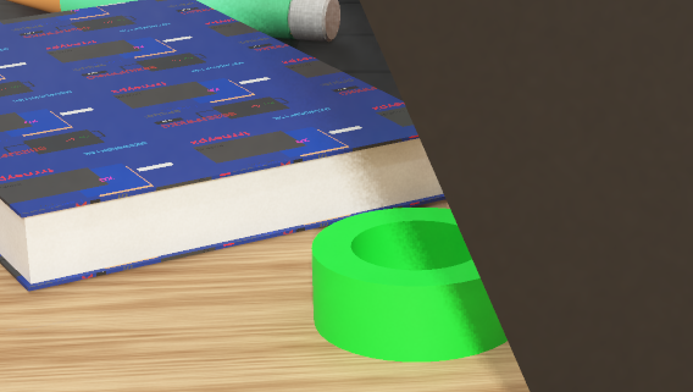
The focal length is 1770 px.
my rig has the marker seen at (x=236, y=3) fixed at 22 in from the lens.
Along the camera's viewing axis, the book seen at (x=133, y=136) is 16.4 in out.
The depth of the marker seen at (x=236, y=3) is 22 in.
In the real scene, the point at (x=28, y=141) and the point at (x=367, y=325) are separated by 4.5 in, point to point.
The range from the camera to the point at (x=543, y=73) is 8.7 in.
